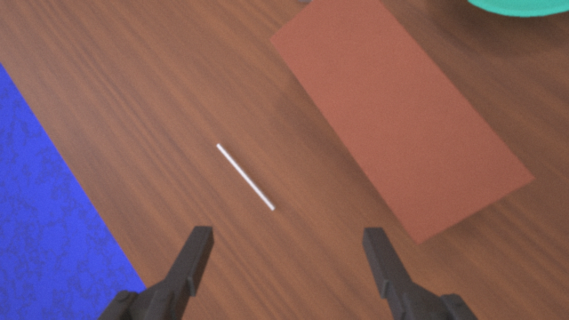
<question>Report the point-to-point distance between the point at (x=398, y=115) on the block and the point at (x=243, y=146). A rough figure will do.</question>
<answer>roughly 0.13 m</answer>
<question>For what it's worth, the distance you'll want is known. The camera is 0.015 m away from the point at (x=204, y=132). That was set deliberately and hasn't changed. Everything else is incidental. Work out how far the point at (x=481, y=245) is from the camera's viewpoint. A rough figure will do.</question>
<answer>About 0.18 m.</answer>
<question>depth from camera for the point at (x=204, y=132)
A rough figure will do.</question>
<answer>It looks closer to 0.25 m, so I'd double-check that 0.015 m.</answer>
